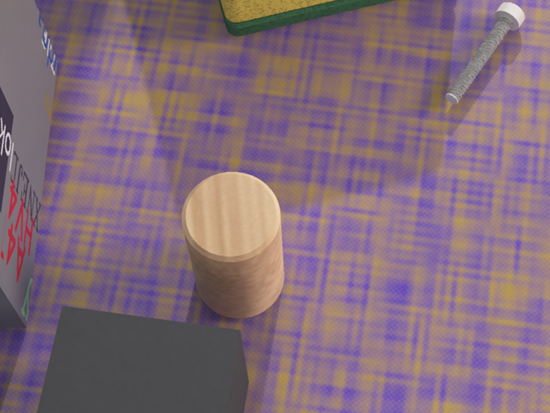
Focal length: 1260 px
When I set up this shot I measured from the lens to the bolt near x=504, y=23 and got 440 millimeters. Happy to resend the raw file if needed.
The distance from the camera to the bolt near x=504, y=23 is 440 millimeters.
